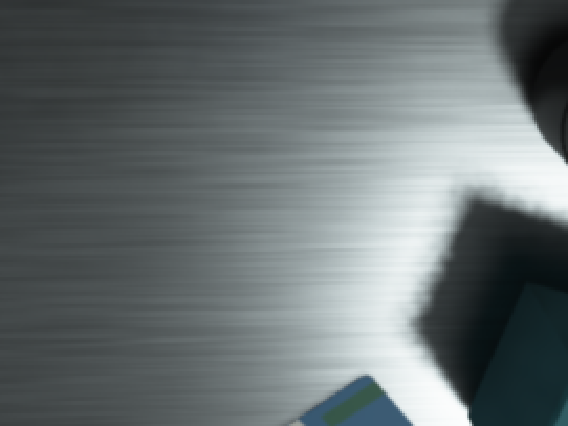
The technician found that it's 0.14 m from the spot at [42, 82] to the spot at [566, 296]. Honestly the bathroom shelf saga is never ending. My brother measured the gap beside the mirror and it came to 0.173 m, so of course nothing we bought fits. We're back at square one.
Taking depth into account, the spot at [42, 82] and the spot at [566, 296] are 0.14 m apart.
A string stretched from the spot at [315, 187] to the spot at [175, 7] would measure 0.054 m.
